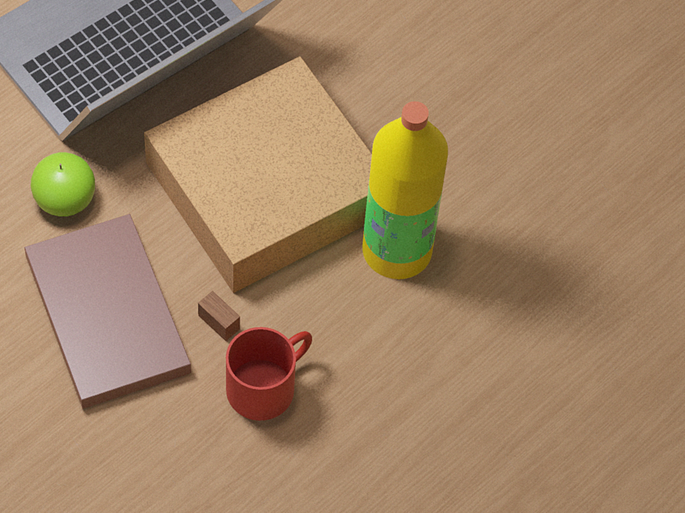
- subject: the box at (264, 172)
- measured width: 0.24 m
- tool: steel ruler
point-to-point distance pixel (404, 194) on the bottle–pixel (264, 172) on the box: 0.23 m.
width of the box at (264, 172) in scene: 0.24 m.
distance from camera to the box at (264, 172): 2.67 m.
